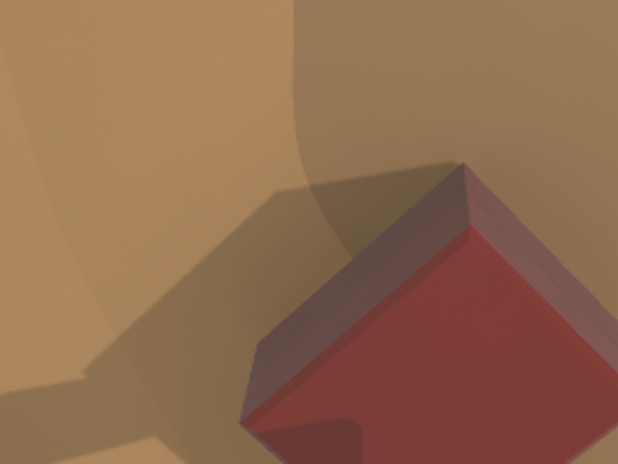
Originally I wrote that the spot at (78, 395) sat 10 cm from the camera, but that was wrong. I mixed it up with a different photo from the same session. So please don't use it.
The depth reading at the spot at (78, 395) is 25 cm.
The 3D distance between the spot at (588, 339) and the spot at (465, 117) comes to 4 cm.
